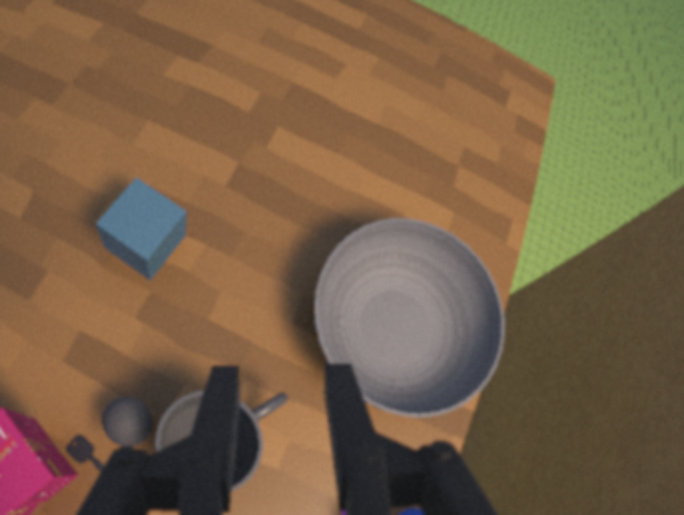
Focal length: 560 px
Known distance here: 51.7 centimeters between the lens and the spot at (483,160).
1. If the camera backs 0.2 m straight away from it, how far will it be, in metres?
It works out to 0.717 m.
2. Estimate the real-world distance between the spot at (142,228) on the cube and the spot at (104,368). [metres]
I get 0.102 m.
